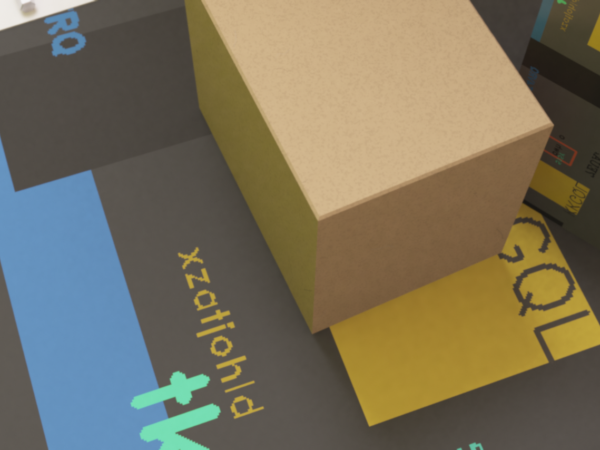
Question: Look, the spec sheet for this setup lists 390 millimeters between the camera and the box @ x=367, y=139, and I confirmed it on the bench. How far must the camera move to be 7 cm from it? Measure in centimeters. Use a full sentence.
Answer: That would be 32 cm.

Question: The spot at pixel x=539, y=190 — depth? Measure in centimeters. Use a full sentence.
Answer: The distance from the camera to the spot at pixel x=539, y=190 is 48.8 cm.

